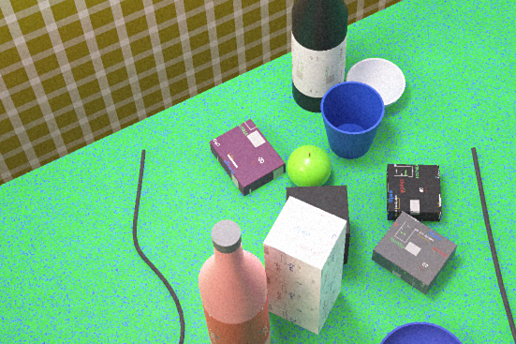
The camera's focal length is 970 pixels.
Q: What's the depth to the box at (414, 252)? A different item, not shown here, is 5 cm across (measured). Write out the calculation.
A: Real size ~ 8.8 cm
Opposite edges: (385, 233), (442, 270)
Size in the image = sqrt((442 - 385)**2 + (270 - 233)**2) = 68 px
Distance from the camera = focal length * real size / size in the image = 970 * 8.8 / 68 = 125.5 cm
